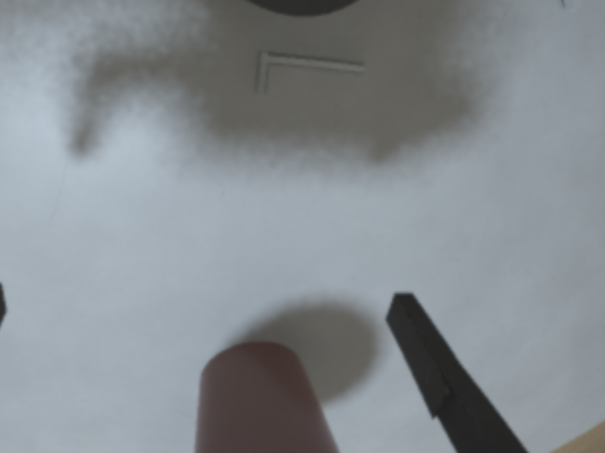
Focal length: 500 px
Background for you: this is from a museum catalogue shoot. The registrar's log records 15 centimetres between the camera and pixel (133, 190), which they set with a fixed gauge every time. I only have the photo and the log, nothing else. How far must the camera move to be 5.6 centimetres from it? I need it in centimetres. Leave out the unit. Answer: 9.4
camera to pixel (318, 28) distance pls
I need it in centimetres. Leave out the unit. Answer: 13.9
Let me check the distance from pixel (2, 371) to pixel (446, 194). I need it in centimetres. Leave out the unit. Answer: 19.1
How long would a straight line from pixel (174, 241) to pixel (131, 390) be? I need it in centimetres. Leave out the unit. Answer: 7.8
